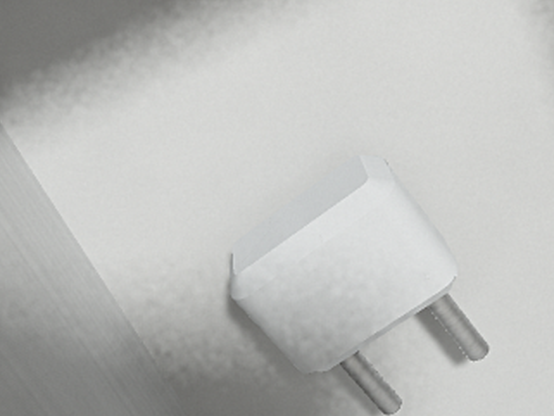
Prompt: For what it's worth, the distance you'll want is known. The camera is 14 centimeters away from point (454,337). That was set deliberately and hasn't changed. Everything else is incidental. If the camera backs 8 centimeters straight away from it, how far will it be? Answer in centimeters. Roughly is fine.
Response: 22 centimeters.

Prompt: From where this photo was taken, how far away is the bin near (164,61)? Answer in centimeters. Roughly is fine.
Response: 13 centimeters.

